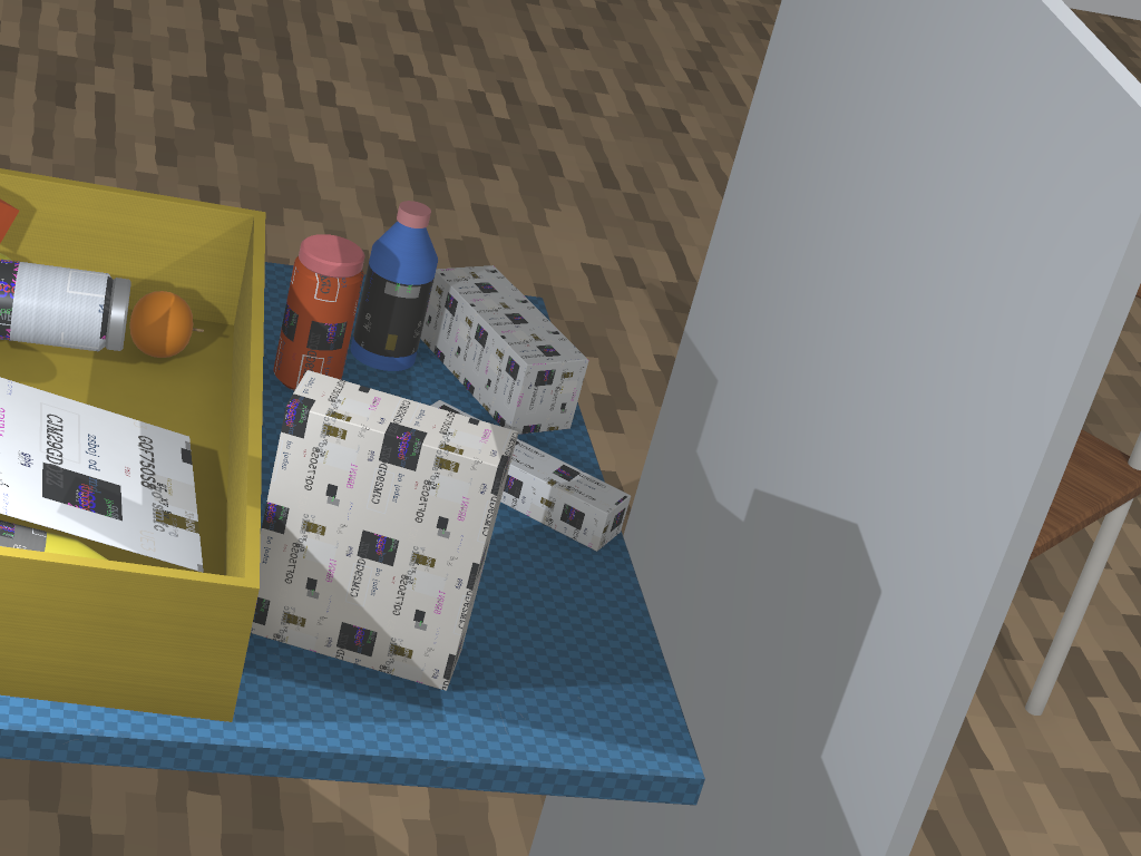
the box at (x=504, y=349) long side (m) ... 0.2
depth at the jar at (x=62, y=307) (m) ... 1.91
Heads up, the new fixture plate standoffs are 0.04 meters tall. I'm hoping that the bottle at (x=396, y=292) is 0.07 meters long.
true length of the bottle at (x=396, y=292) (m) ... 0.16
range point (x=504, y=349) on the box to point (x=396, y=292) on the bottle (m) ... 0.11
